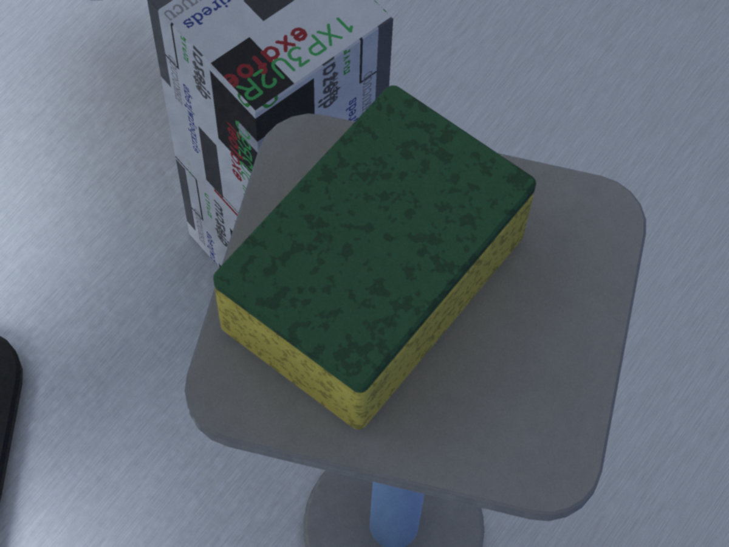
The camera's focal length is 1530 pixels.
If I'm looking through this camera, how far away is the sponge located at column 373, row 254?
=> 47.4 centimetres.
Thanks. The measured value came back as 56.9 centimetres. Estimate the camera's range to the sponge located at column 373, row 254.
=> 56.9 centimetres.
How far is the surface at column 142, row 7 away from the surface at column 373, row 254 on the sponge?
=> 54.1 centimetres.
